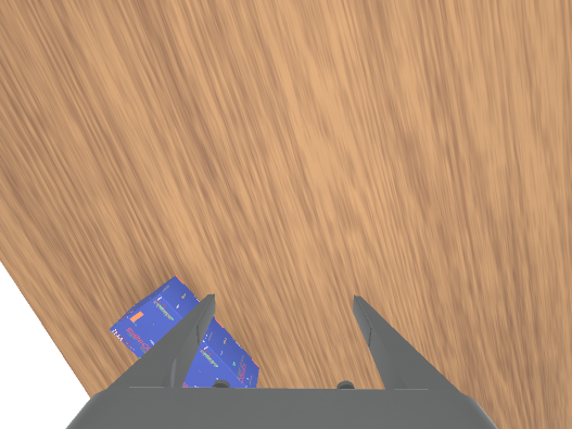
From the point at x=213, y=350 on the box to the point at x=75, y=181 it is 22.2 cm.
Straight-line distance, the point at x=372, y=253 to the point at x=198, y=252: 18.8 cm.
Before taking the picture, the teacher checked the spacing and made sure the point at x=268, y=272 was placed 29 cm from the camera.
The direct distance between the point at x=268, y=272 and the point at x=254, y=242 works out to 3.7 cm.
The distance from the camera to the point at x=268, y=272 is 29 cm.
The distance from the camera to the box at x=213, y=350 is 26.9 cm.
